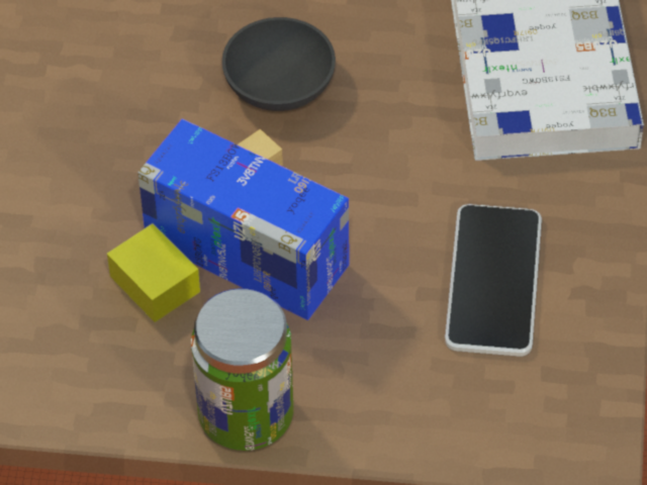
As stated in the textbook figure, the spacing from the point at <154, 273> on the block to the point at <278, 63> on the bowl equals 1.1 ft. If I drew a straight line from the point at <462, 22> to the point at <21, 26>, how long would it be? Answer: 1.6 ft
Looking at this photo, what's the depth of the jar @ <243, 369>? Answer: The camera is 7.9 ft from the jar @ <243, 369>.
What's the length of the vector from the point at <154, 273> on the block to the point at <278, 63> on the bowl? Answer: No need to estimate: it's 1.1 ft.
